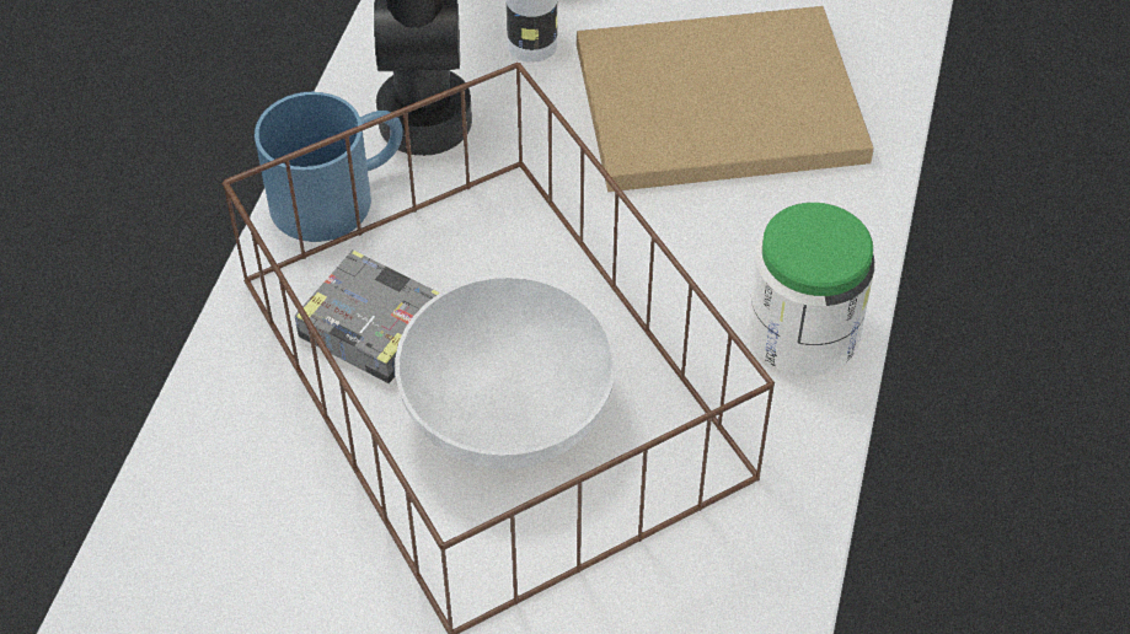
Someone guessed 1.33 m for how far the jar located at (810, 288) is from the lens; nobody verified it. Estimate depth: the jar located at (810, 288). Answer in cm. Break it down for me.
True span ≈ 13.0 cm
Opposite edges: (800, 373), (823, 203)
Span in pixels = √((823 - 800)² + (373 - 203)²) = 172 px
Focal length ≈ 1760 px
Depth = focal length · true span / span in pixels = 1760 · 13.0 / 172 = 133.0 cm
